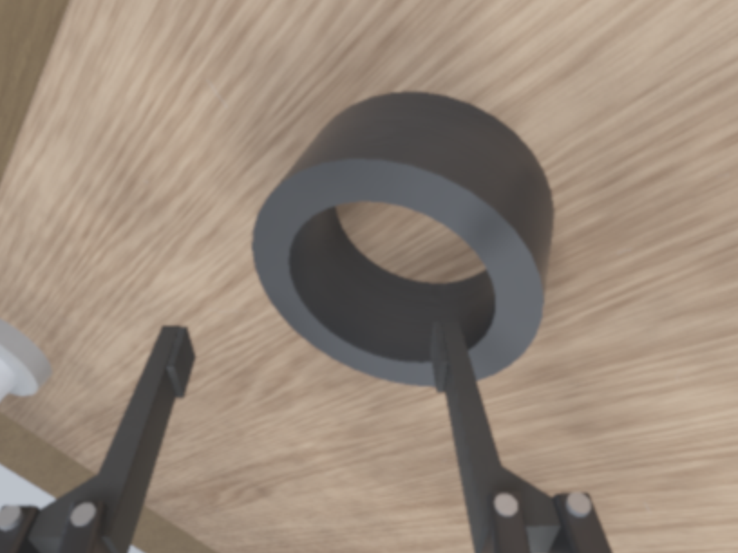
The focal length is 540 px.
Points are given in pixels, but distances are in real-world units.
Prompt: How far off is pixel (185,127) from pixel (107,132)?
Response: The Euclidean distance from pixel (107,132) to pixel (185,127) measures 46 mm.

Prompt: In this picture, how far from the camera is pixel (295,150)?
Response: The distance between the lens and pixel (295,150) is 223 mm.

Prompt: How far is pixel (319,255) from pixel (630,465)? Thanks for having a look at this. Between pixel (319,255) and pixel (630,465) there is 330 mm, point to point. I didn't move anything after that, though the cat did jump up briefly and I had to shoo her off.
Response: Pixel (319,255) and pixel (630,465) are 330 mm apart.

